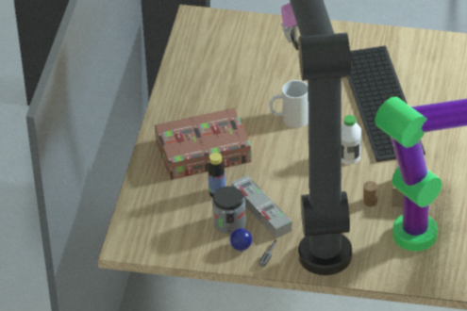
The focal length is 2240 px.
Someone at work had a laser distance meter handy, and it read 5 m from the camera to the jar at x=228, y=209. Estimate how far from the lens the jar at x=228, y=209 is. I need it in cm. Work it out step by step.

Distance ≈ 500.0 cm (as stated)
Answer: 500.0 cm
